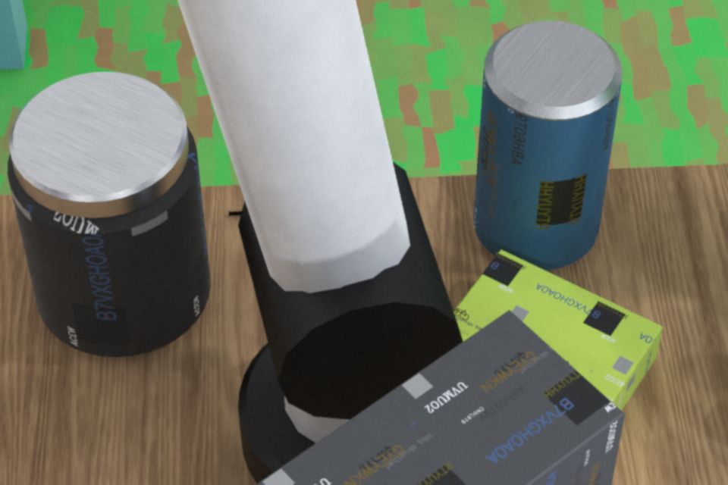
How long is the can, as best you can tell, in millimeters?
126mm
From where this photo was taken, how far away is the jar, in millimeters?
838mm
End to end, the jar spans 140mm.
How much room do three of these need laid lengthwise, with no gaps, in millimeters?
420mm
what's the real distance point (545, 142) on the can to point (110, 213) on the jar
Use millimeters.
205mm
